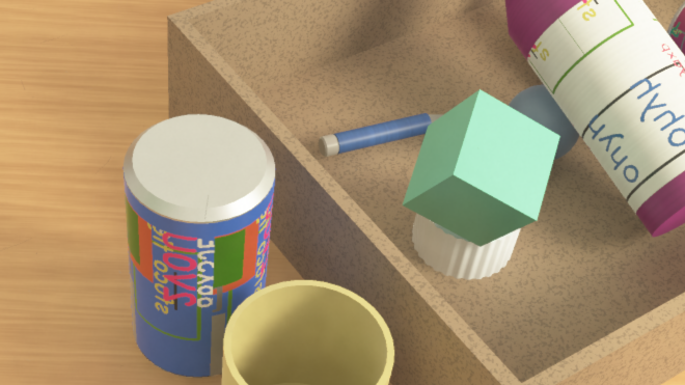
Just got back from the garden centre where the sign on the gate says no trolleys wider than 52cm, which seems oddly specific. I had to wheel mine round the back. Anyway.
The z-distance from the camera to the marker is 65cm.
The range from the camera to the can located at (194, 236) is 46.2cm.
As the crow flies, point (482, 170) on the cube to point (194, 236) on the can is 15cm.
